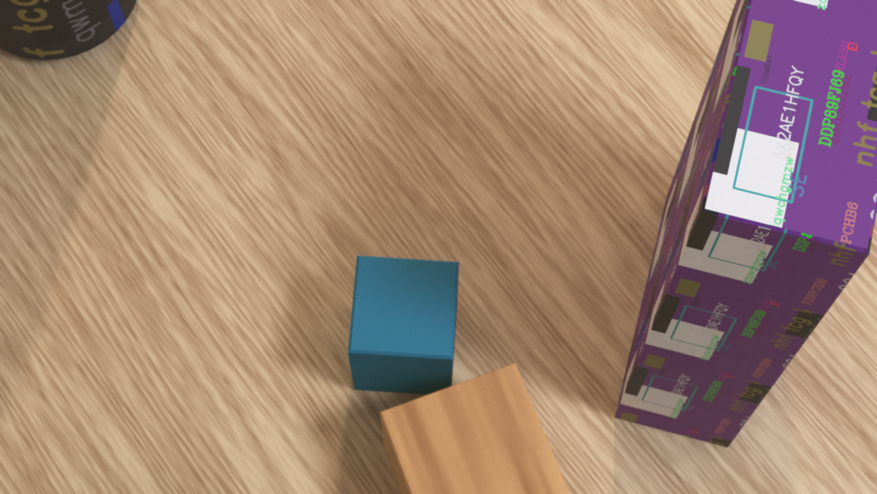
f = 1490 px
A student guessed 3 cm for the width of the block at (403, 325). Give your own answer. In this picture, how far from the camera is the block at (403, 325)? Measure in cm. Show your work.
Real size ≈ 3.4 cm
Endpoints: (351, 322), (454, 329)
Size in pixels = √((454 - 351)² + (329 - 322)²) = 103 px
Depth = focal length · real size / size in pixels = 1490 · 3.4 / 103 = 49.2 cm
